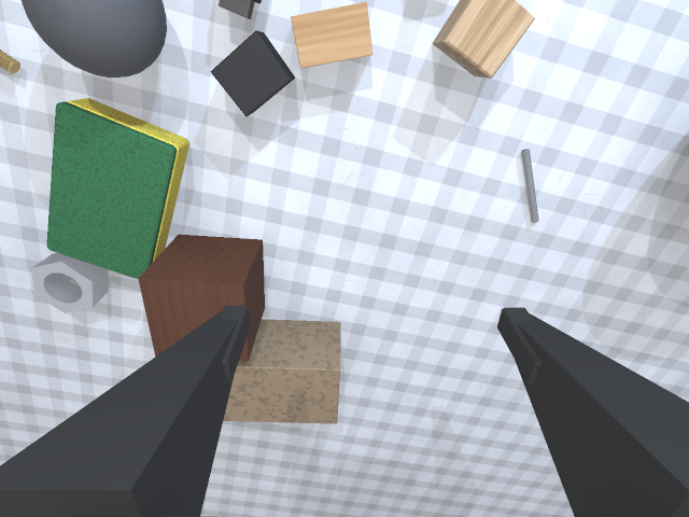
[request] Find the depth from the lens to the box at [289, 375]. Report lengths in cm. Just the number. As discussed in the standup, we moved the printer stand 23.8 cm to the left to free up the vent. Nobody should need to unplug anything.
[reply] 25.3
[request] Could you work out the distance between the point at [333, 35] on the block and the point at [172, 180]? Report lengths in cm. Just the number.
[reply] 12.3
